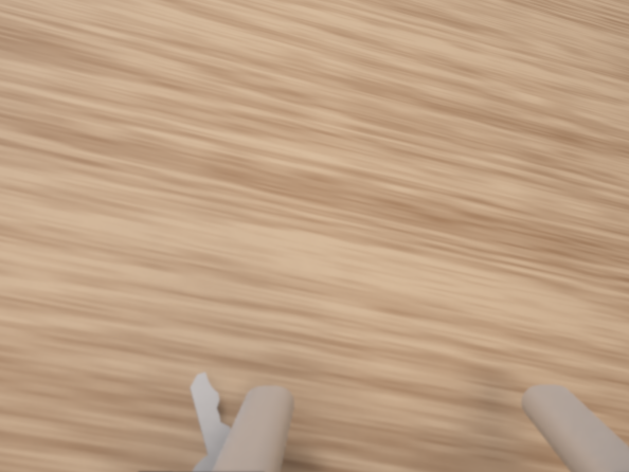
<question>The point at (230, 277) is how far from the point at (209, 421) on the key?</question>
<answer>4.7cm</answer>
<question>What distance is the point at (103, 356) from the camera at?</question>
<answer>15.3cm</answer>
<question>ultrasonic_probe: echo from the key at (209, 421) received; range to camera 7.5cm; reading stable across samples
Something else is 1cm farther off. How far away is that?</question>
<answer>8.5cm</answer>
